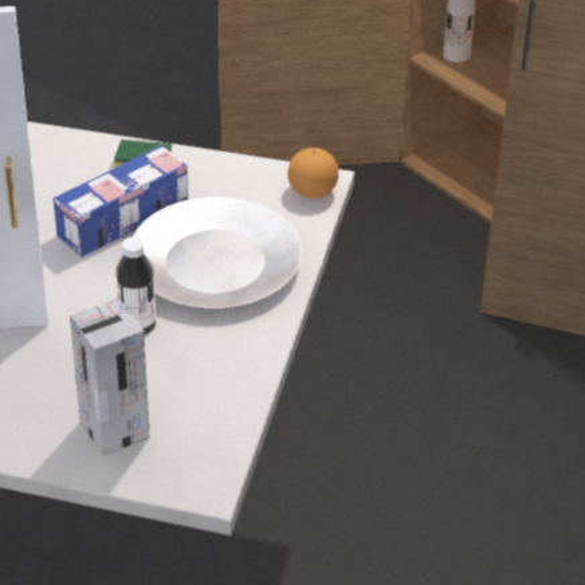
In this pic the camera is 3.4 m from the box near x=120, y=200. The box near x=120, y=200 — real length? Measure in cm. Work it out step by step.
Distance from the camera = 340.0 cm (as stated)
Edges: (57, 232), (186, 167)
Size in pixels = sqrt((186 - 57)^2 + (232 - 167)^2) = 144 px
Focal length ≈ 1630 px
True size = distance from the camera * size in pixels / focal length = 340.0 * 144 / 1630 = 30.0 cm
